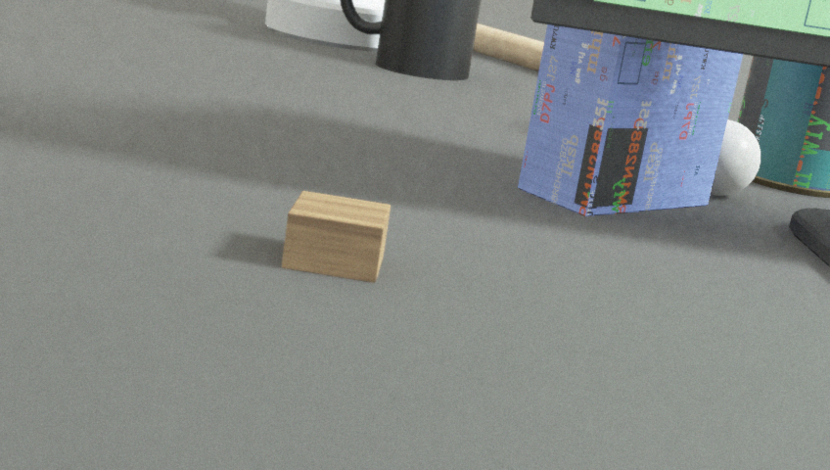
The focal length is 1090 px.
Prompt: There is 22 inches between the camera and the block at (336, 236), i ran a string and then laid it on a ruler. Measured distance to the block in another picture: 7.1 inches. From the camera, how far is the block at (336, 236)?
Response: 22 inches

